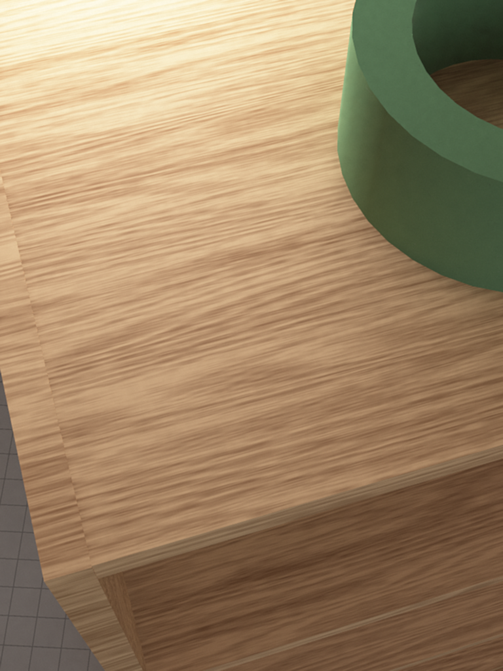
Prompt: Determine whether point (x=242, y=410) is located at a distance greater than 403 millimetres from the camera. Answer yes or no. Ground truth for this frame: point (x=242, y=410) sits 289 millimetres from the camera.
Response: no

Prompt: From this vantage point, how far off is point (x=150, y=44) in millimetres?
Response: 360

